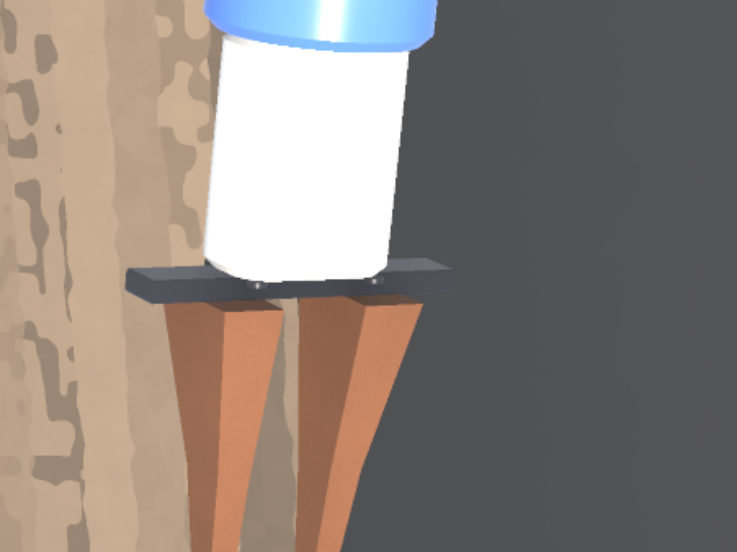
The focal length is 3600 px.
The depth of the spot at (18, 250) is 4312 millimetres.
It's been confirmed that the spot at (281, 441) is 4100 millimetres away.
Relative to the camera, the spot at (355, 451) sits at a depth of 915 millimetres.
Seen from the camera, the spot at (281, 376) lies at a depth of 4086 millimetres.
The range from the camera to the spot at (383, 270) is 911 millimetres.
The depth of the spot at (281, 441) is 4100 millimetres.
